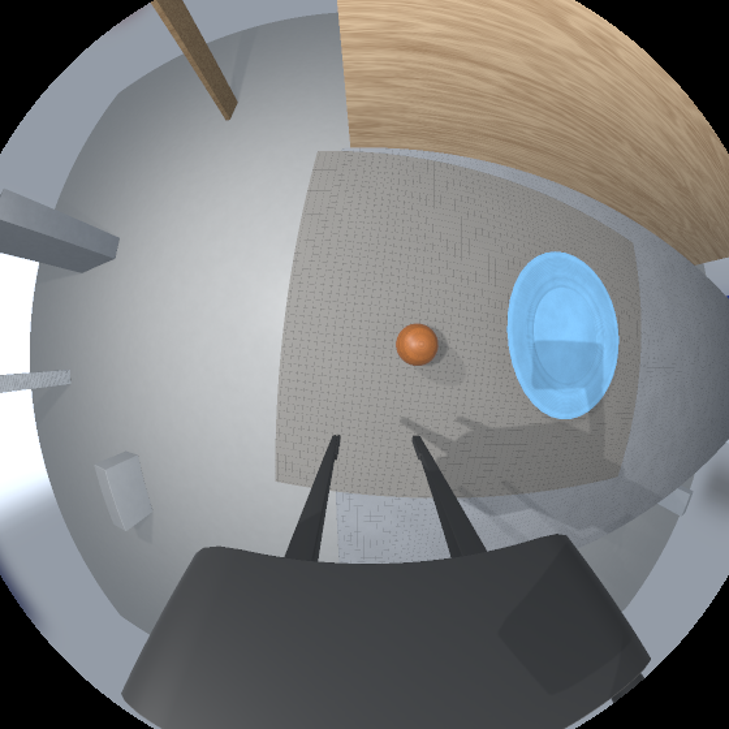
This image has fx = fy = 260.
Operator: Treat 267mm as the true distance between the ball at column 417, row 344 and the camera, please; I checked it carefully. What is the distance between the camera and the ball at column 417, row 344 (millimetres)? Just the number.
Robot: 267
